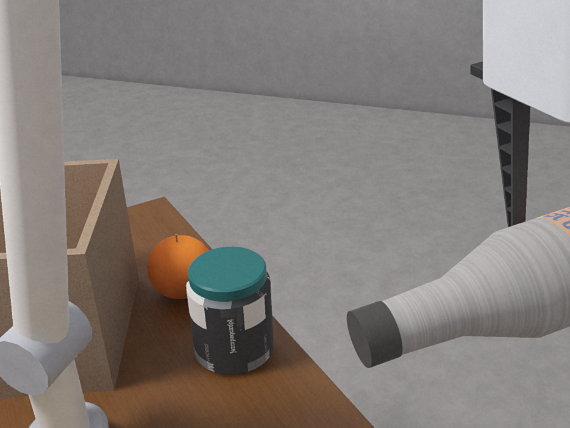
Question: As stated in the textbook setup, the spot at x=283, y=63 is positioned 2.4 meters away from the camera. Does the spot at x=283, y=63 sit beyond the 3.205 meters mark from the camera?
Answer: no

